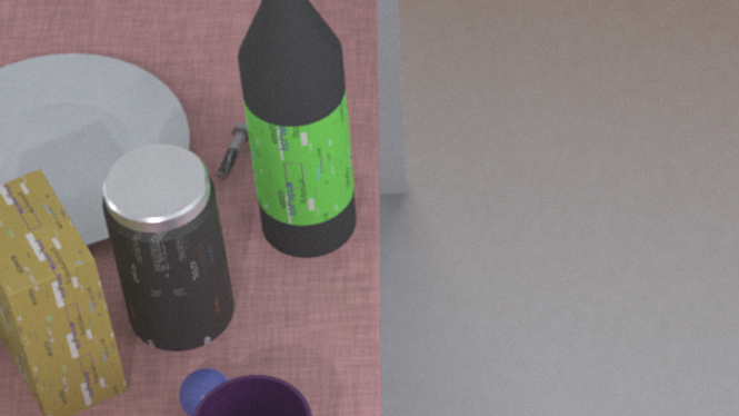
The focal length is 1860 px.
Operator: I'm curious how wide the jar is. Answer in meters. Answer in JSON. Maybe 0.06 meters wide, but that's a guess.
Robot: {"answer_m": 0.08}
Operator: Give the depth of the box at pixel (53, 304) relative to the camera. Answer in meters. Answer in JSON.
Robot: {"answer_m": 1.27}
